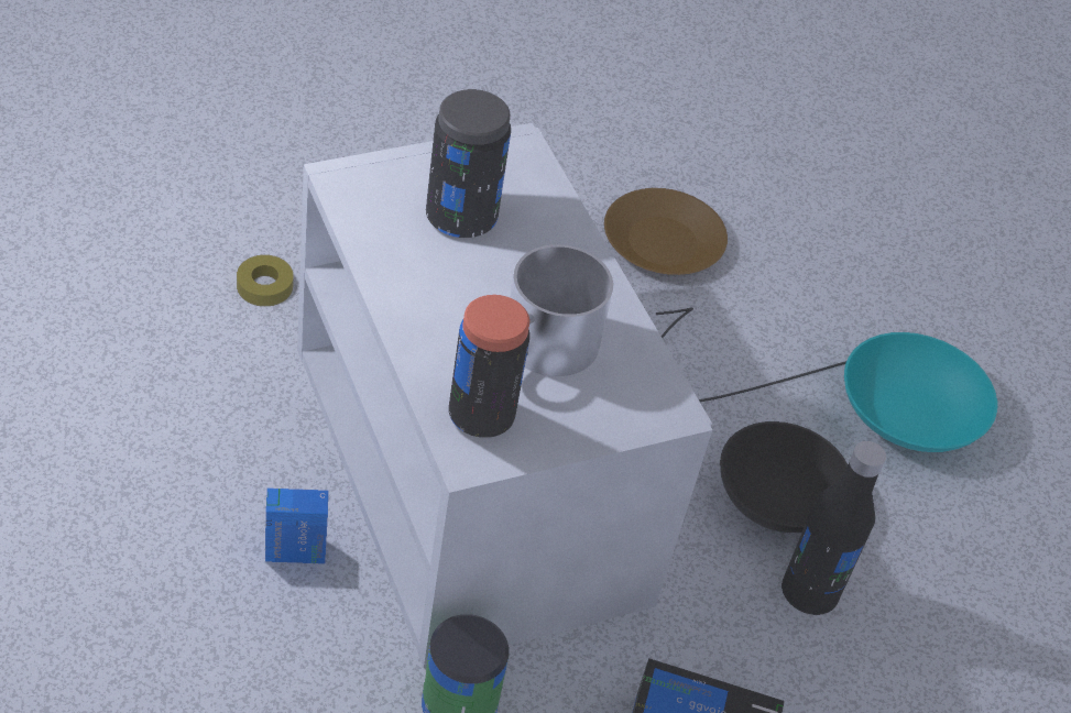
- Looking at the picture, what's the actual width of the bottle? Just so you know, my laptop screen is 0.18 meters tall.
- 0.06 meters
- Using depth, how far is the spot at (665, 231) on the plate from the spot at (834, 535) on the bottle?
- 0.57 meters
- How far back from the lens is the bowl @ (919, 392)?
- 1.96 meters
